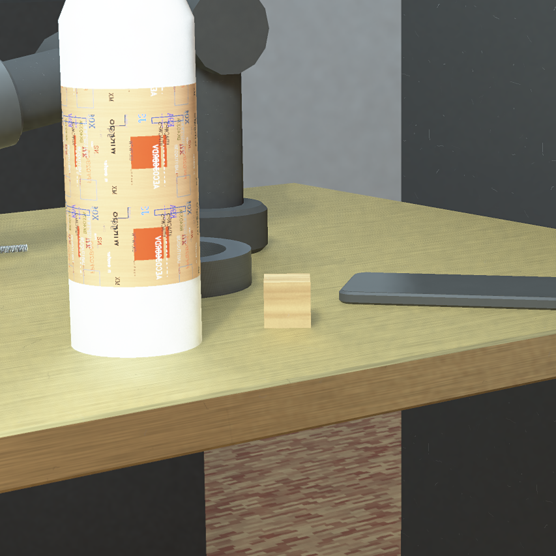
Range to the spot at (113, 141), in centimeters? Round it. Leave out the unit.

91

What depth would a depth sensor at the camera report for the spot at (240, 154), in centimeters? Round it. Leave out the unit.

125

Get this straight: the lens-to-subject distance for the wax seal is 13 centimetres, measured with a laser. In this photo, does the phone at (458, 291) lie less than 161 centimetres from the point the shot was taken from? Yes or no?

yes

